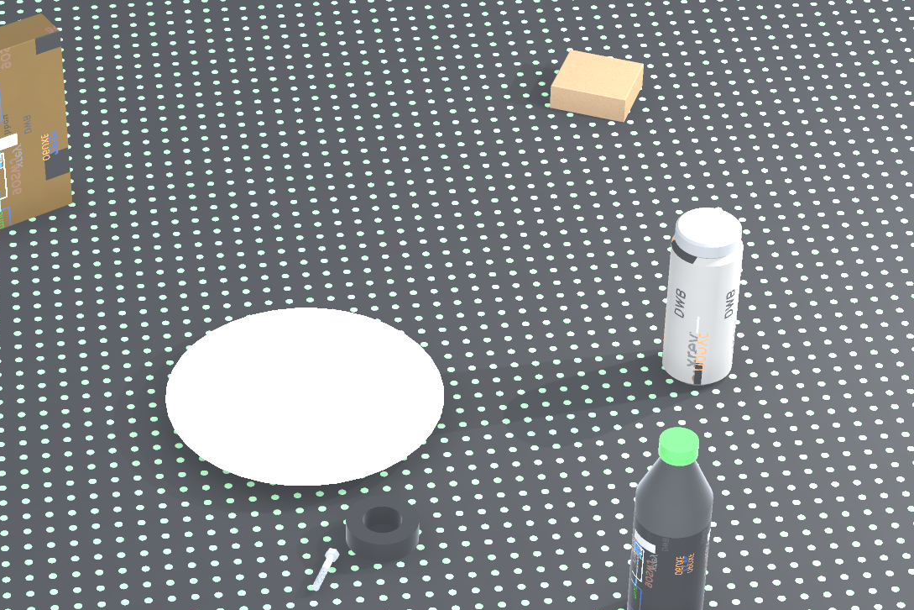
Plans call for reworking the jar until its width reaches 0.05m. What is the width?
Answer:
0.06m.
